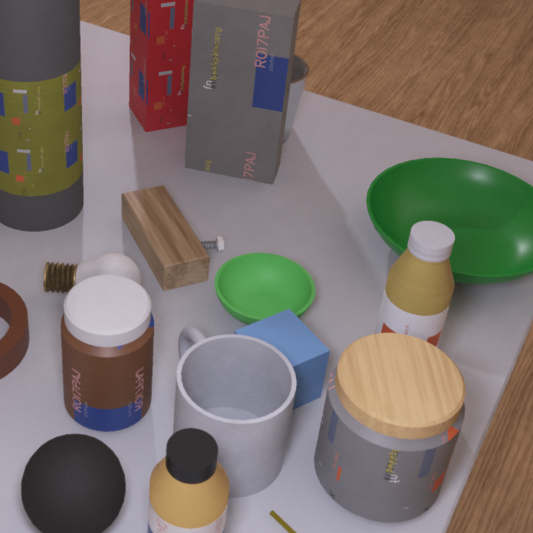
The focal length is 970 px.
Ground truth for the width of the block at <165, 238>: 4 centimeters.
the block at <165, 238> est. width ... 4 centimeters
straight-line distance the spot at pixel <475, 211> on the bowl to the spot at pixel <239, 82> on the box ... 21 centimeters
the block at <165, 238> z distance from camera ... 69 centimeters
